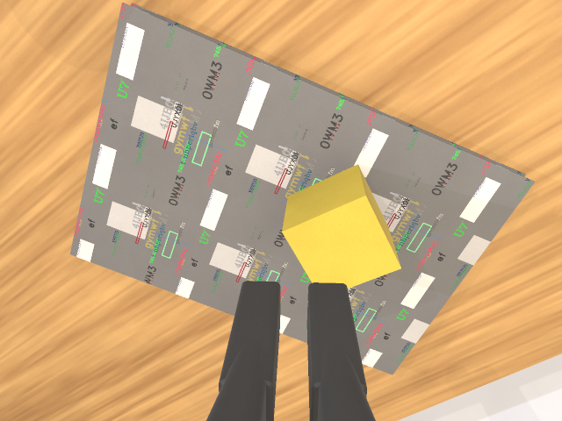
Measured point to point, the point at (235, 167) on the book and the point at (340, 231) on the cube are 70 millimetres apart.
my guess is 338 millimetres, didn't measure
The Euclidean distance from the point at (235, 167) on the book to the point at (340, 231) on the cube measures 70 millimetres.
